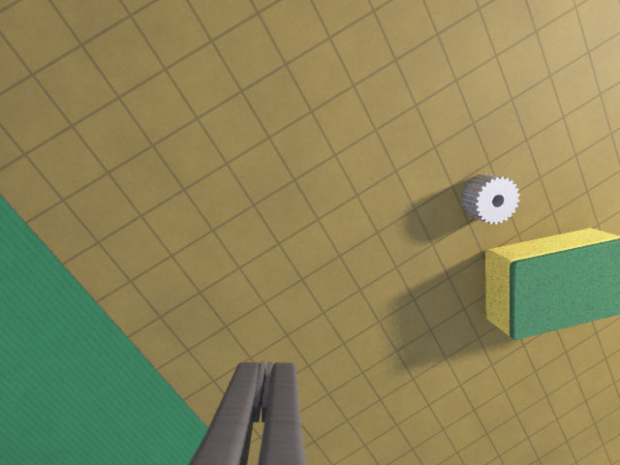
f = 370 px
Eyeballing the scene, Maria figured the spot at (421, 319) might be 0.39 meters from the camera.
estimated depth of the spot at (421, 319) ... 0.331 meters
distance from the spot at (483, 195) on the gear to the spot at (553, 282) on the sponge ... 0.092 meters
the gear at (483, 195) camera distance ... 0.286 meters
